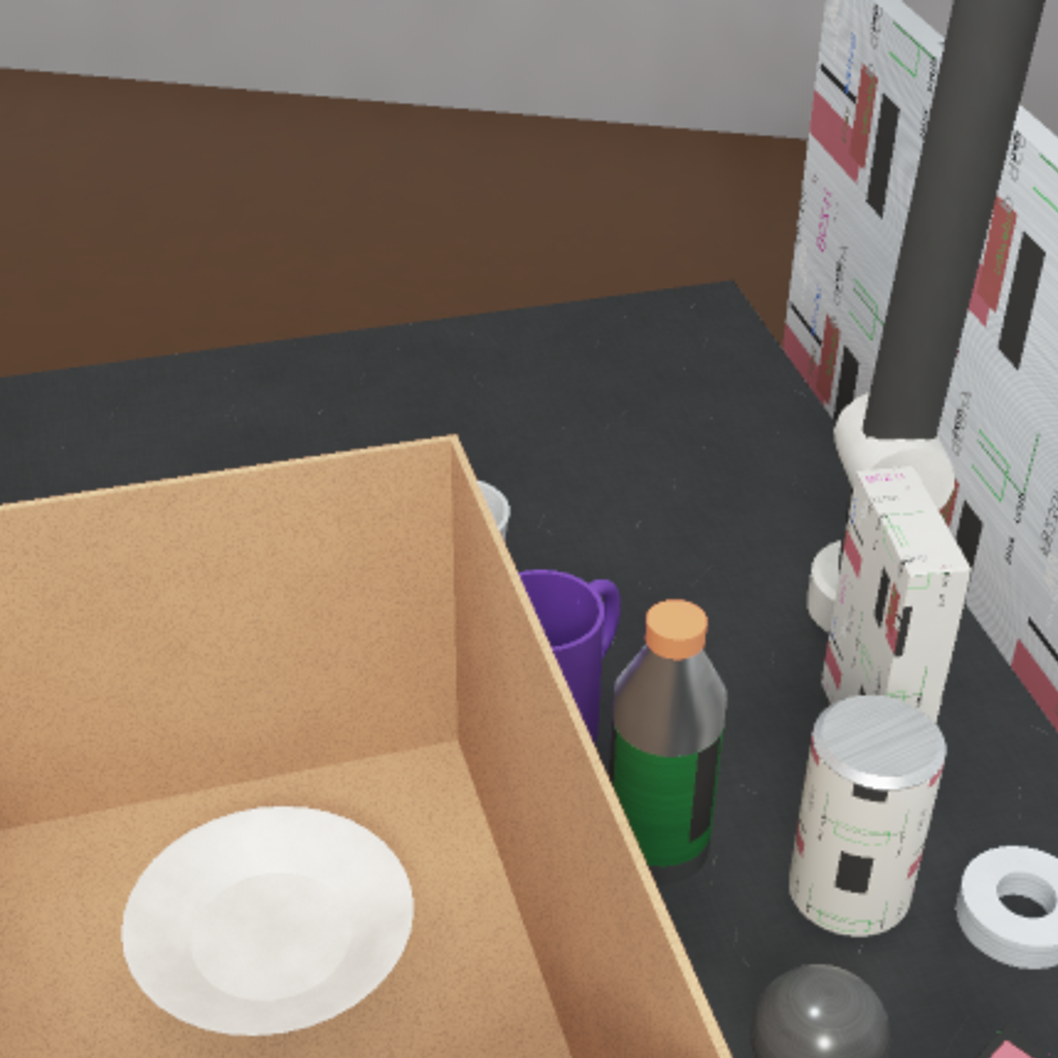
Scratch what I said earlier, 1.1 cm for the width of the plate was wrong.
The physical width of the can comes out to 6.2 cm.
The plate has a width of 14.7 cm.
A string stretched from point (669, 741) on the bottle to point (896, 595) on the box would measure 15.1 cm.
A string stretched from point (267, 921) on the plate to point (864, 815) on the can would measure 31.6 cm.
